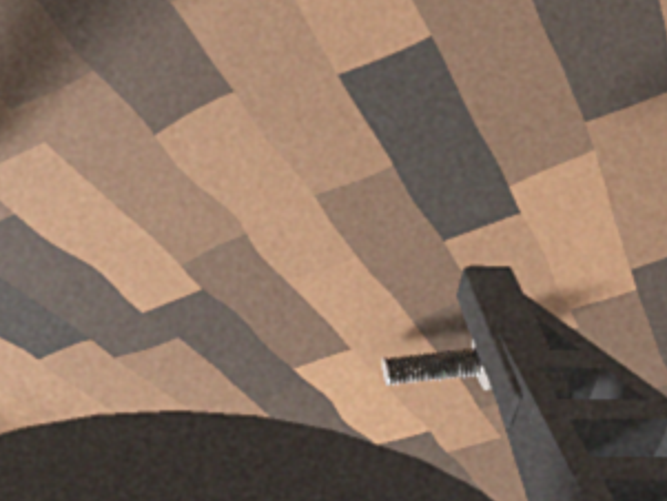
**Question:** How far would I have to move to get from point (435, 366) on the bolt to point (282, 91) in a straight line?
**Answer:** 3.1 in

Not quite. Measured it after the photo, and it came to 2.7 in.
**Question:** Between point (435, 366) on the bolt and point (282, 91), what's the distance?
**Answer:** 2.7 in

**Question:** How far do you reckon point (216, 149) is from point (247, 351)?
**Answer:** 2.1 in

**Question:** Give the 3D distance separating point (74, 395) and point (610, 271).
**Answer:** 3.9 in

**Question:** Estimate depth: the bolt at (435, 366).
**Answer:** 6.2 in

